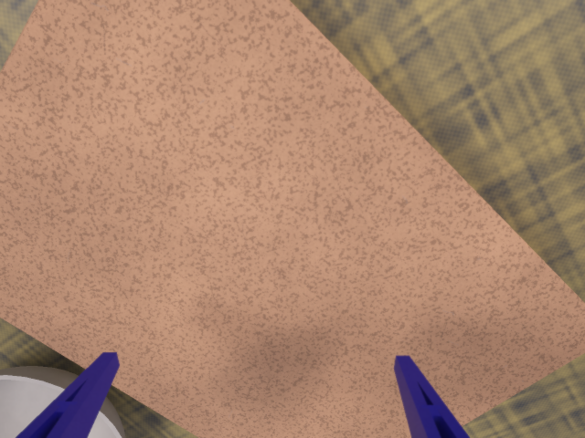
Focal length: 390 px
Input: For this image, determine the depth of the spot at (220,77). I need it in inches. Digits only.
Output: 4.6
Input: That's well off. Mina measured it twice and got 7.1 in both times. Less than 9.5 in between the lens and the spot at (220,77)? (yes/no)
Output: Yes.
